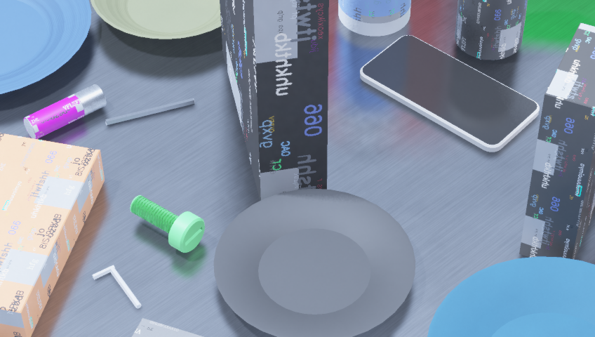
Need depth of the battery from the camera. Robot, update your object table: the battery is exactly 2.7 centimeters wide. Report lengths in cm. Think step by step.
Physical size ≈ 2.7 cm (from the question)
Edges: (59, 100), (70, 122)
Size in the image = sqrt((70 - 59)^2 + (122 - 100)^2) = 25 px
Focal length ≈ 1400 px
Distance from the camera = focal length * physical size / size in the image = 1400 * 2.7 / 25 = 151.2 cm
